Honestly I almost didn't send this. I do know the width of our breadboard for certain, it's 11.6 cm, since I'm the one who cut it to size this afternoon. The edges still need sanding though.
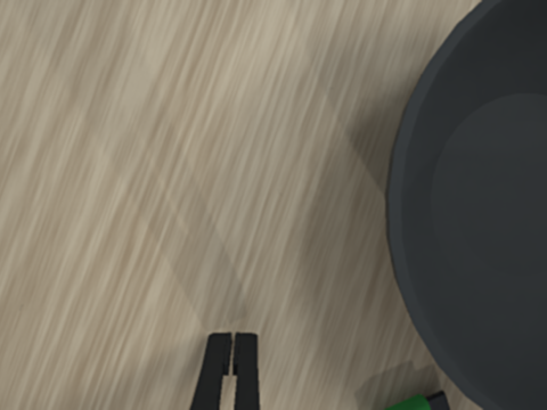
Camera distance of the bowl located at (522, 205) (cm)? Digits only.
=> 17.5
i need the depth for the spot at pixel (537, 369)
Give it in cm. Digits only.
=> 16.1
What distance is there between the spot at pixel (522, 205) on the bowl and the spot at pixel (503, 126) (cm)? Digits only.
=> 2.6
